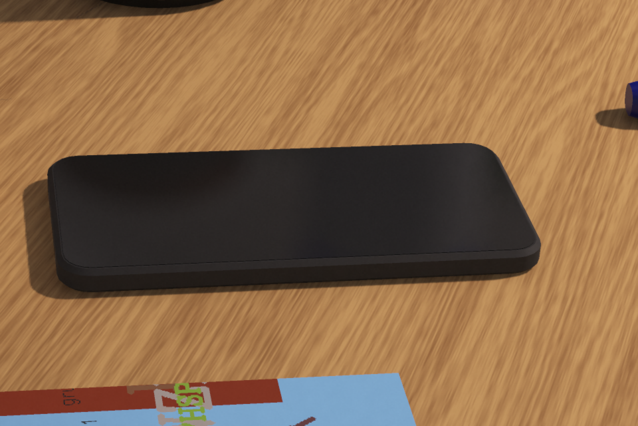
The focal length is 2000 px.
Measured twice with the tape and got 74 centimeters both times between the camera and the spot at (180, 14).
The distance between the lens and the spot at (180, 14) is 74 centimeters.
